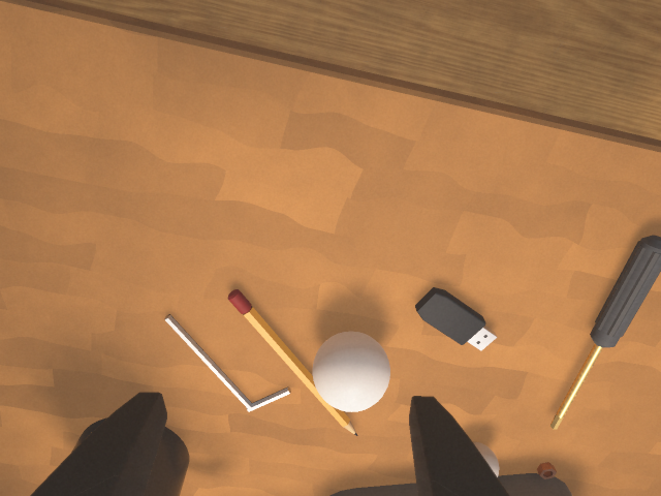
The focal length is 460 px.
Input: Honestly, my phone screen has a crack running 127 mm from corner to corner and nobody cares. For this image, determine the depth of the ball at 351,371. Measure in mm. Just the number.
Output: 219
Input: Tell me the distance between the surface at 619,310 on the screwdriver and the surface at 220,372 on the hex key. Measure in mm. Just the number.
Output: 212
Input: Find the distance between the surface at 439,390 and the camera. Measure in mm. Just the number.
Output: 273
